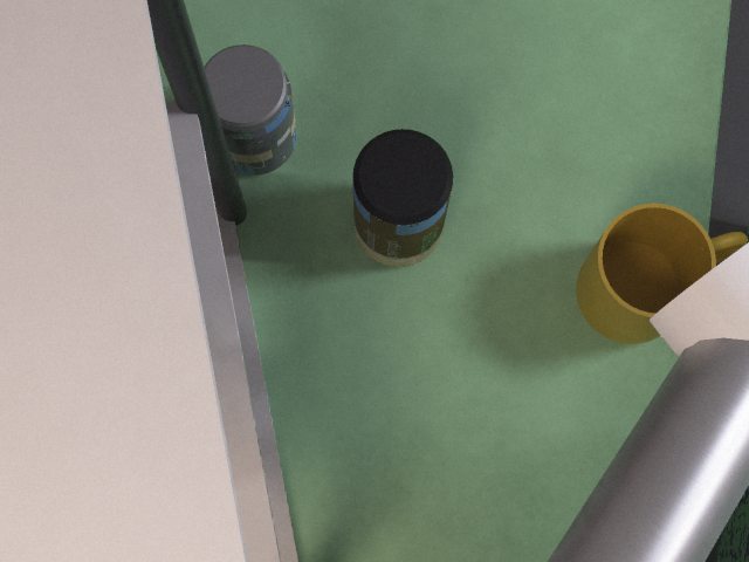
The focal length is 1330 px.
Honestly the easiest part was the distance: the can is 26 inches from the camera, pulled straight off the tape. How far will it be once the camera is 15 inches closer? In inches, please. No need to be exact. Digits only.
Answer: 11
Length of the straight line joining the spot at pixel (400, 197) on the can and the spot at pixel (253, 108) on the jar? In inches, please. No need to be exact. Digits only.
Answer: 4
